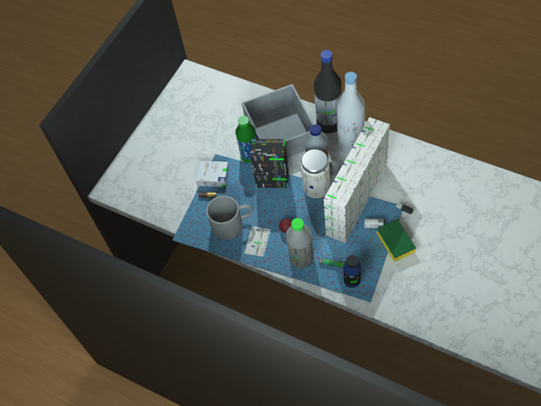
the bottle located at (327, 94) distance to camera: 2.15 metres
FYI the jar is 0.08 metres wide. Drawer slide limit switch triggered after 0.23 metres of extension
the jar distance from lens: 2.21 metres
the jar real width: 0.08 metres
